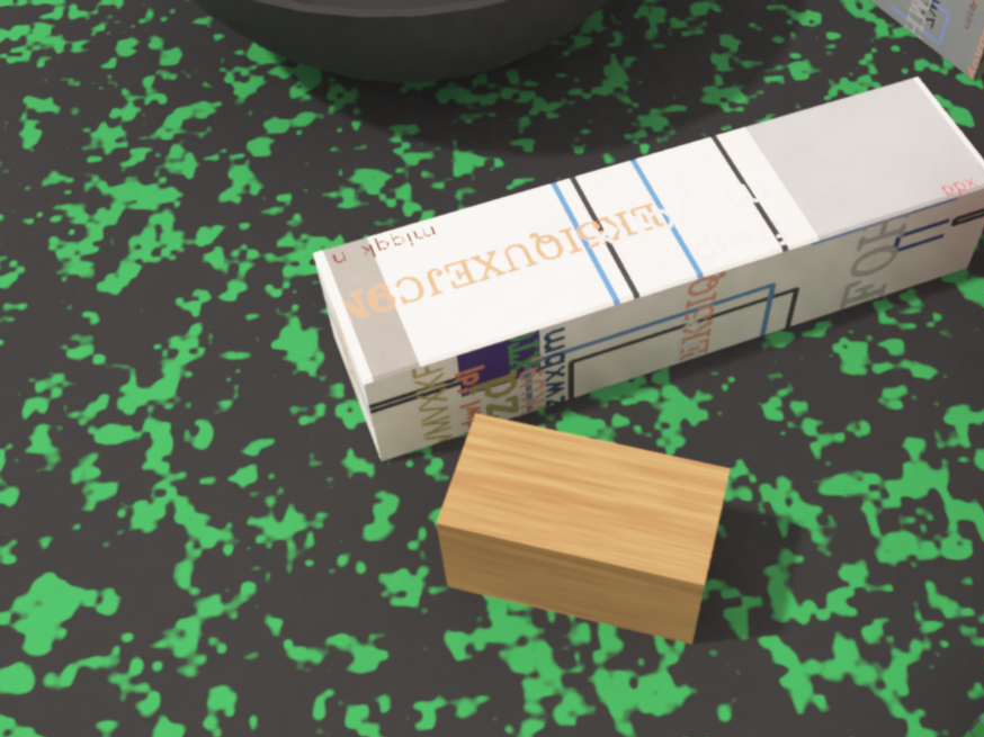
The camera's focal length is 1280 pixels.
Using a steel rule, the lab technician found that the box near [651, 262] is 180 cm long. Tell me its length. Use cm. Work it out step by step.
180 cm can't be right, so I'll go by the picture.
Distance from the camera ~ 33.3 cm
Opposite edges: (343, 358), (975, 150)
Apparent size = sqrt((975 - 343)**2 + (358 - 150)**2) = 665 px
True size = distance from the camera * apparent size / focal length = 33.3 * 665 / 1280 = 17.3 cm
